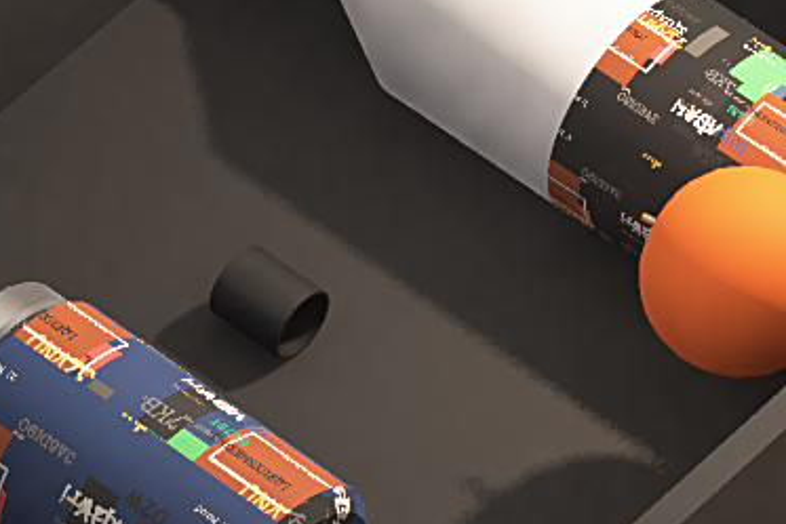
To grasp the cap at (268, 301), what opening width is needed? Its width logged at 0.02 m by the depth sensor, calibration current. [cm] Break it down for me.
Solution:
Actual size ≈ 2.0 cm, as given
No estimate is needed, so the answer is 2.0 cm.
